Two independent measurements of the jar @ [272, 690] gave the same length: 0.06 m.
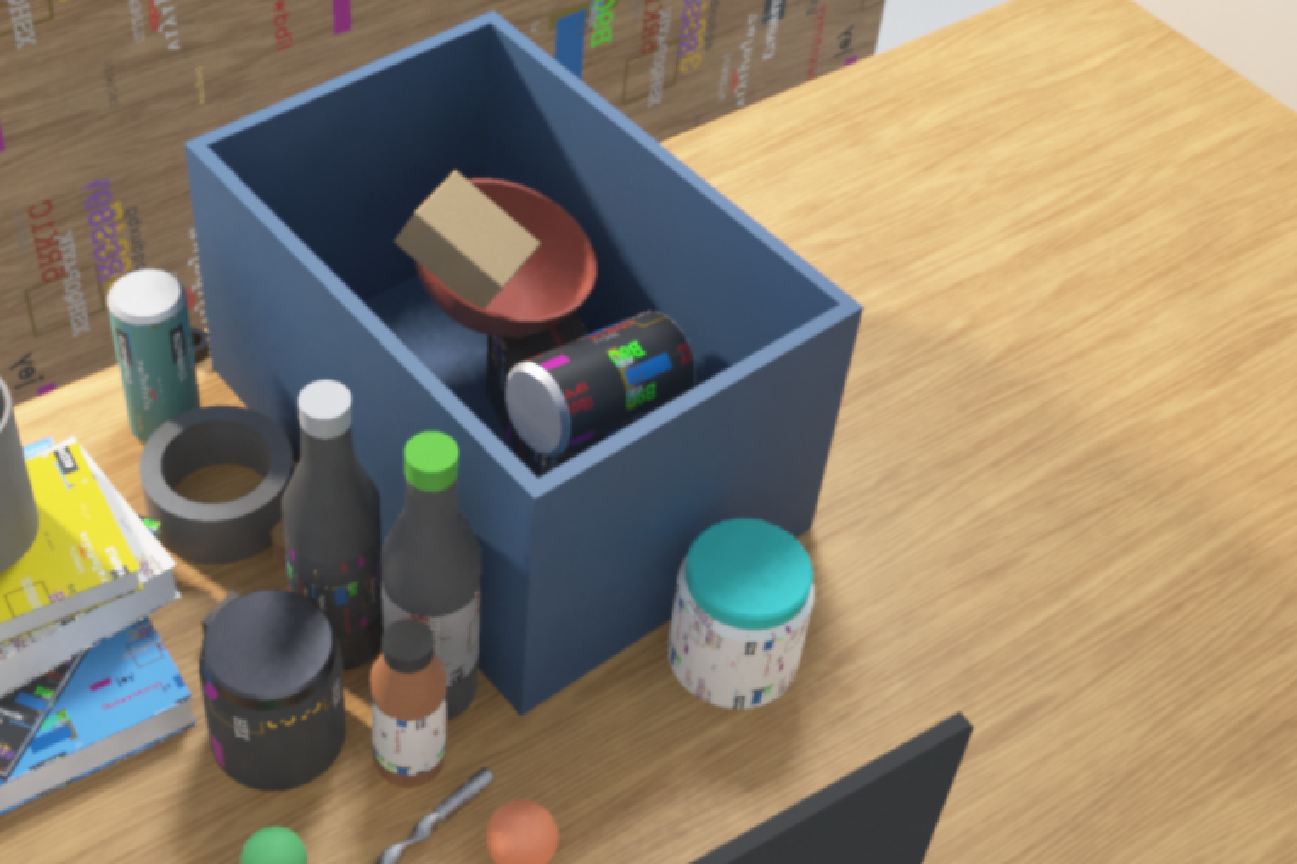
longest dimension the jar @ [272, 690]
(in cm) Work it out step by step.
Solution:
Real span = 6.0 cm (as stated)
There's nothing to calculate: the length is 6.0 cm.
